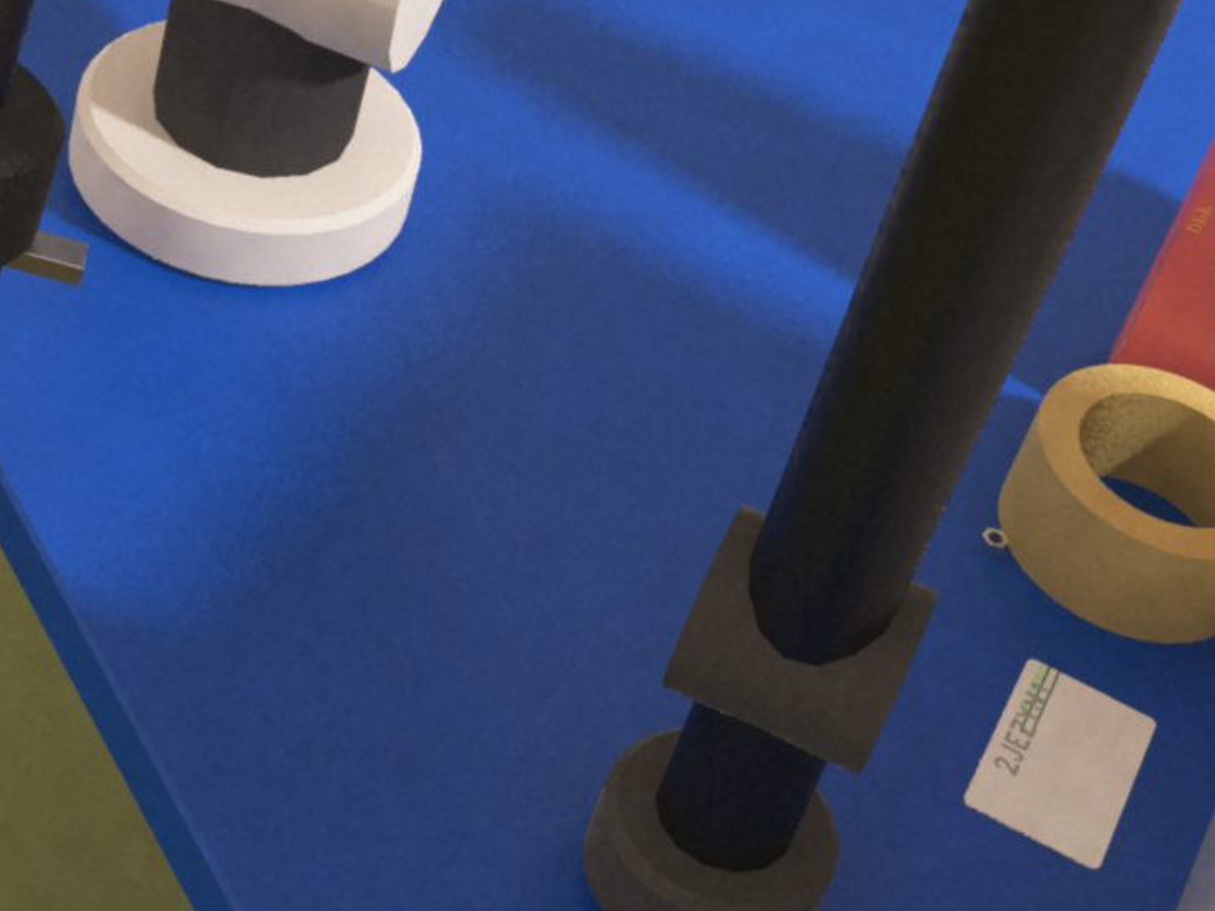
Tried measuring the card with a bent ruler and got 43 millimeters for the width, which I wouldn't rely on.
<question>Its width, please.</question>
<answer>53 millimeters</answer>
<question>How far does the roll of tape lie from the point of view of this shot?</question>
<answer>1117 millimeters</answer>
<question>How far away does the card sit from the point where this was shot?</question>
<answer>1078 millimeters</answer>
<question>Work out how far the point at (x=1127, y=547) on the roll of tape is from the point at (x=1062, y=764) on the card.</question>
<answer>91 millimeters</answer>
